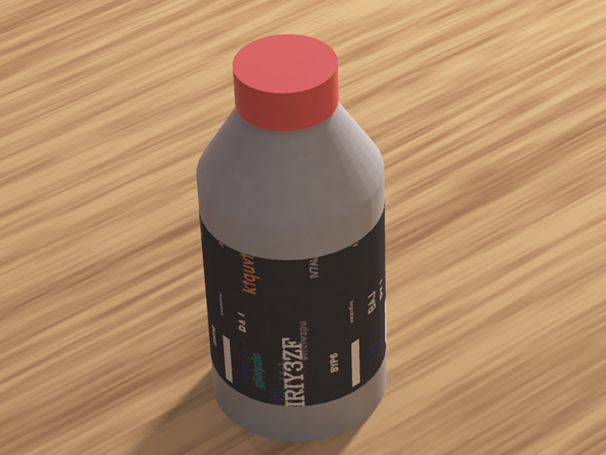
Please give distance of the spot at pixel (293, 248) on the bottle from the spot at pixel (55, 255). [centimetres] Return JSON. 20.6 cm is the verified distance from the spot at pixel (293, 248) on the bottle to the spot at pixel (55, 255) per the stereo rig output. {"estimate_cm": 20.6}
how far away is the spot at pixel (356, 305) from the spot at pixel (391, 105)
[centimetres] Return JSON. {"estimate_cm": 24.9}
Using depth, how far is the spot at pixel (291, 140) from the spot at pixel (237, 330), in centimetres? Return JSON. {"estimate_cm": 9.3}
